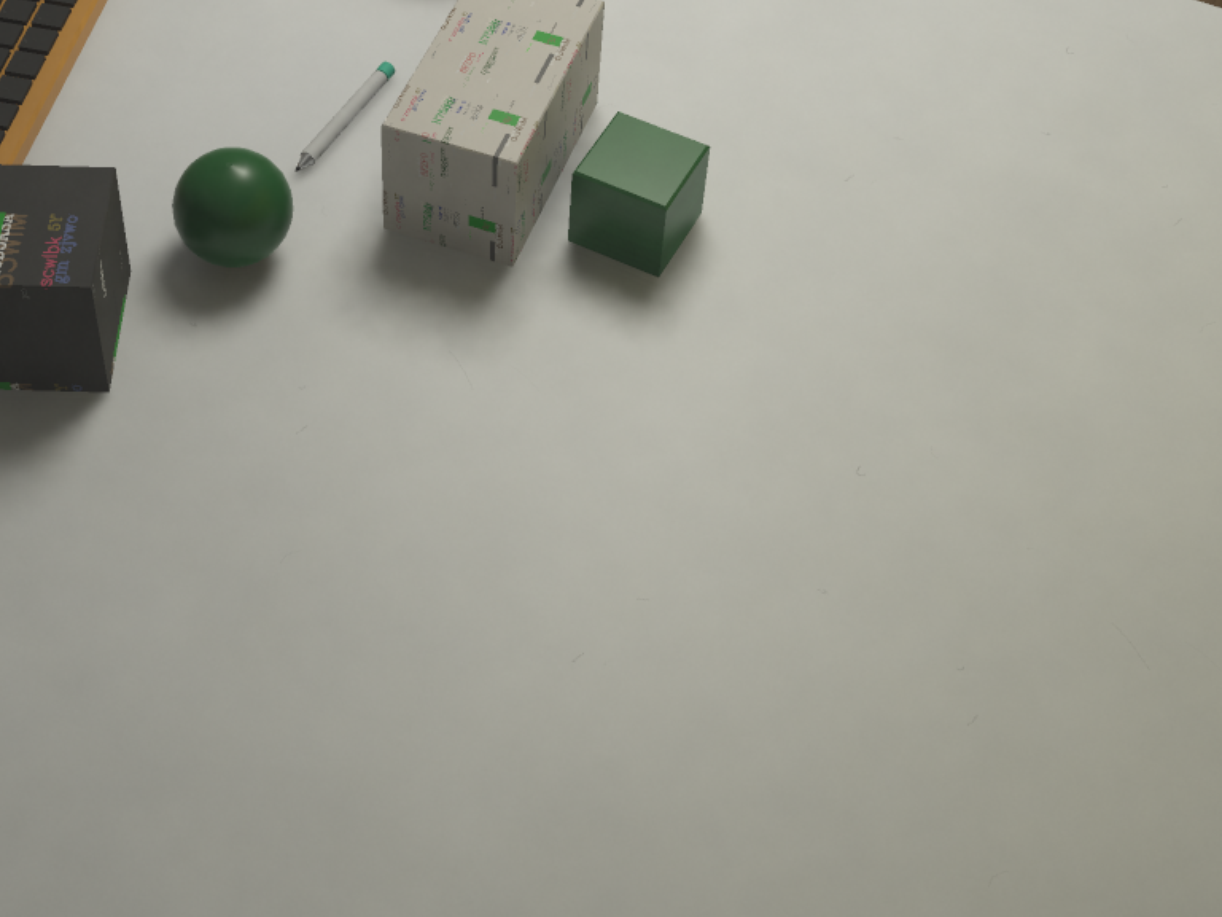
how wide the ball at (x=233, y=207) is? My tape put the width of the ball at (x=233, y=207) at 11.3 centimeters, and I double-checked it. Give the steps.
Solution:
Actual span = 11.3 cm, as given
Answer: 11.3 cm
